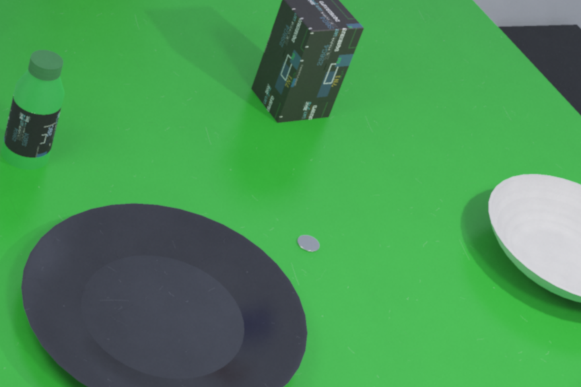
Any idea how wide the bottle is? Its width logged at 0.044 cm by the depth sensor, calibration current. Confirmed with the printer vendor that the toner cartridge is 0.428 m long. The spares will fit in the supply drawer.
Roughly 0.044 m. The 0.044 cm figure must have the wrong number or unit.
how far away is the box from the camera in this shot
1.36 m
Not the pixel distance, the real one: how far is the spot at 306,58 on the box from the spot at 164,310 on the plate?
0.354 m
